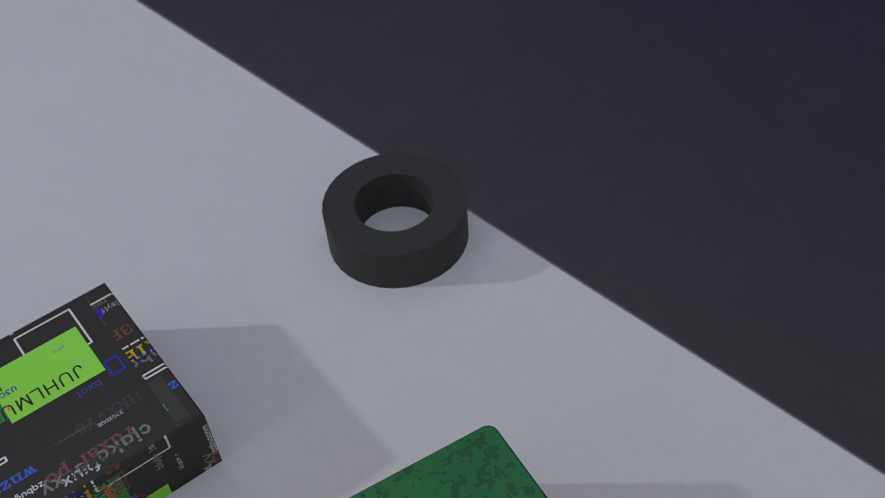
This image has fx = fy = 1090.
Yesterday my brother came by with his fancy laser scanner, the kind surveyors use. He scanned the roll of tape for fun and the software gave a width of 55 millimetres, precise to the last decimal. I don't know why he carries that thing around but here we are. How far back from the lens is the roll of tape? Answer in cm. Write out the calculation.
True size = 5.5 cm (as stated)
Edge pixels: (327, 234), (467, 206)
Size in the image = √((467 − 327)² + (234 − 206)²) = 143 px
Depth = focal length × true size ÷ size in the image = 1090 × 5.5 ÷ 143 = 41.9 cm
